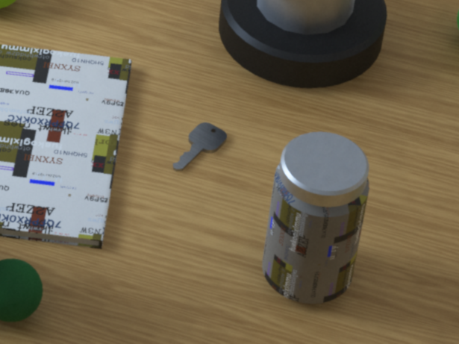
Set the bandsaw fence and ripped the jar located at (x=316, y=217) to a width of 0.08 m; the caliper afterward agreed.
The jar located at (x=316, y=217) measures 0.08 m across.
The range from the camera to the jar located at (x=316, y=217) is 1.69 m.
